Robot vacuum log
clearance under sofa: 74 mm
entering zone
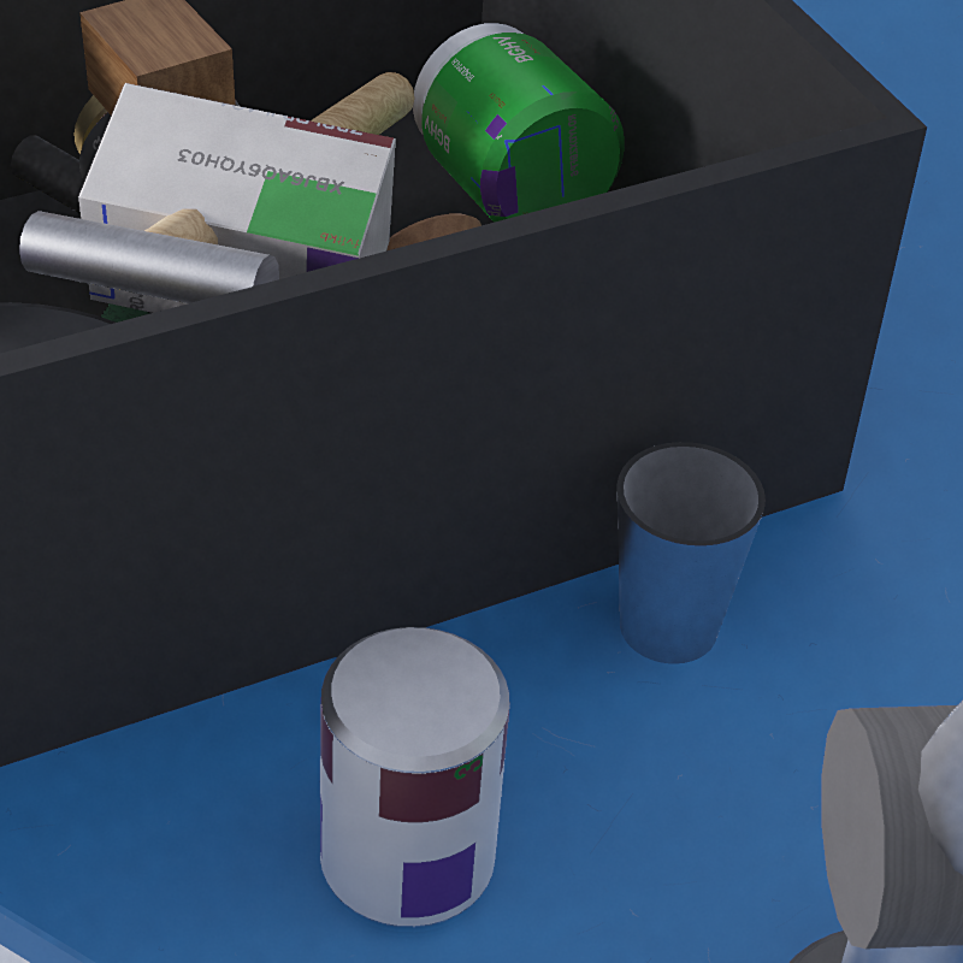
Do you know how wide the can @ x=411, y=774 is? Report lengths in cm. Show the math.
Depth ≈ 88.4 cm
Endpoints: (320, 777), (502, 777)
Span in pixels = 502 - 320 = 182 px
Focal length ≈ 2240 px
Actual span = depth * span in pixels / focal length = 88.4 * 182 / 2240 = 7.2 cm
